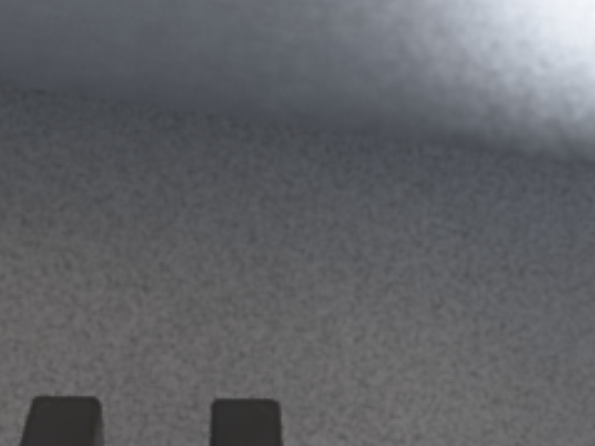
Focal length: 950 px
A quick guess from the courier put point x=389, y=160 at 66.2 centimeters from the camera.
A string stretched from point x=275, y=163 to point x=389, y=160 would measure 14.4 centimeters.
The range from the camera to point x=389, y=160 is 111.7 centimeters.
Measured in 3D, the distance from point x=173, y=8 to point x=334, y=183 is 29.3 centimeters.
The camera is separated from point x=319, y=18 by 112.6 centimeters.
